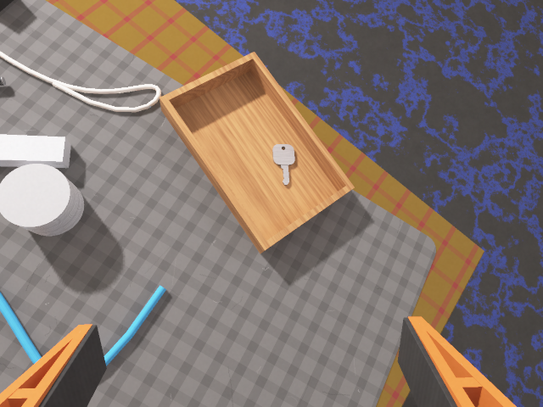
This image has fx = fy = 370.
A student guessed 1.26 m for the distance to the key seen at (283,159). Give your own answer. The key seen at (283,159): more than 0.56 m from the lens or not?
Nope
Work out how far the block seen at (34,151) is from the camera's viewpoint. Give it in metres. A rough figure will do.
Somewhere near 0.32 m.
